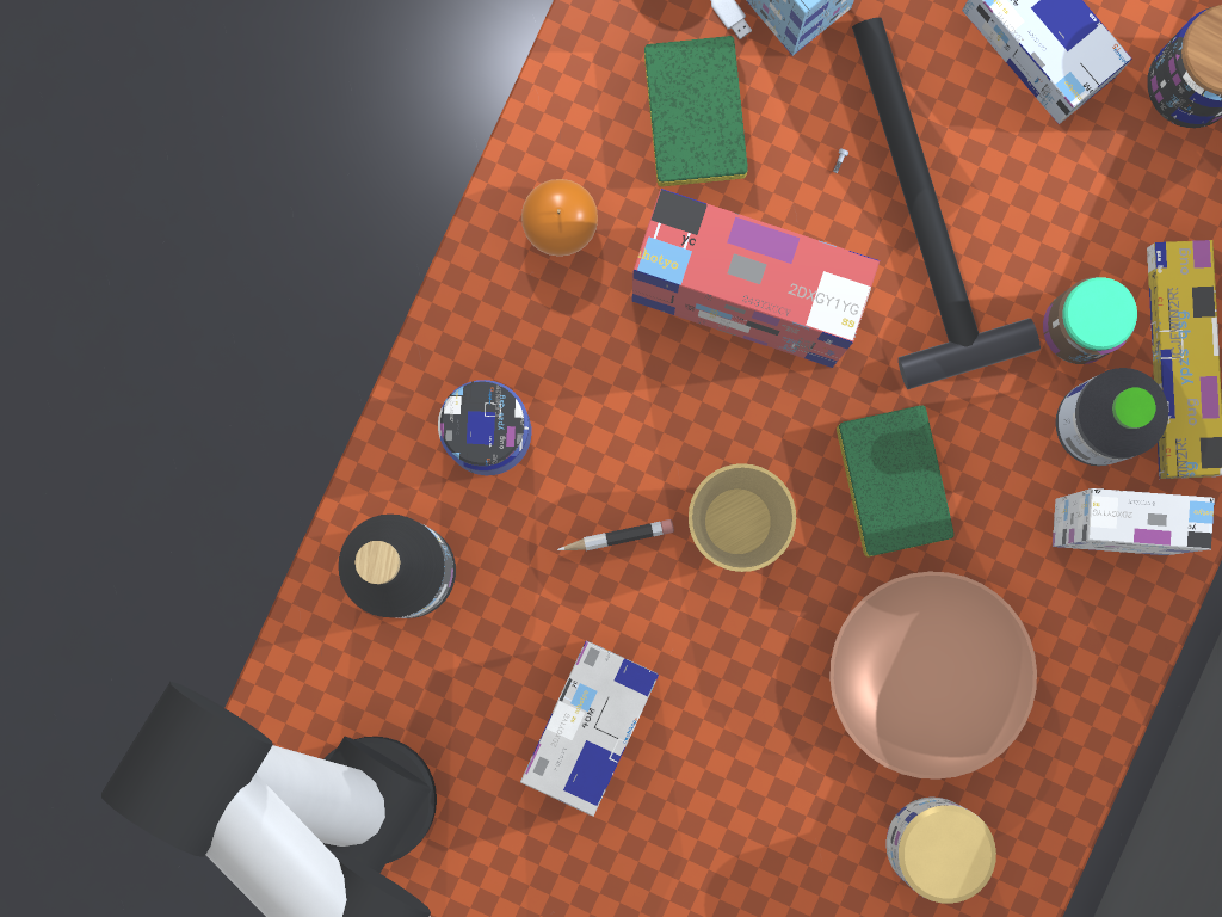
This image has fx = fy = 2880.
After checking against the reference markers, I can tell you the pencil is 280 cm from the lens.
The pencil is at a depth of 280 cm.
